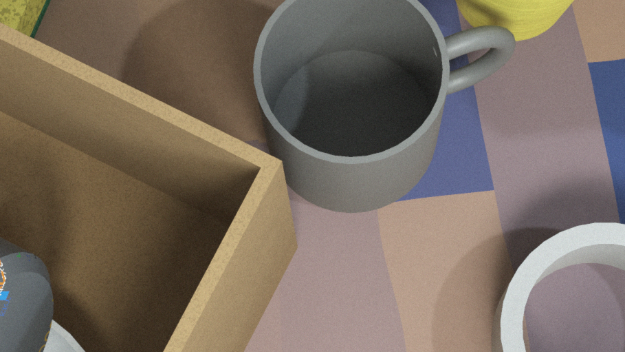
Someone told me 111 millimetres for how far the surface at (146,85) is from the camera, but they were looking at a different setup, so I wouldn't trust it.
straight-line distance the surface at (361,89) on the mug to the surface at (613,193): 130 millimetres
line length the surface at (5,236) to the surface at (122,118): 151 millimetres
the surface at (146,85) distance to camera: 756 millimetres
